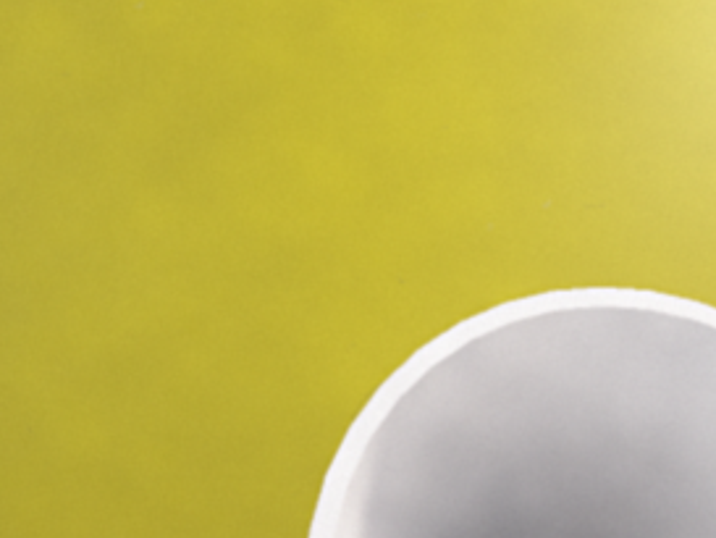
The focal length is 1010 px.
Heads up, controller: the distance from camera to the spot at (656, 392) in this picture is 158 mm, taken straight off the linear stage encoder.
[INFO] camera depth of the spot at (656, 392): 158 mm
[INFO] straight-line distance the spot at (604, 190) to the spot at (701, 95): 46 mm
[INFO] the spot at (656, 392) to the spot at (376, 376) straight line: 88 mm
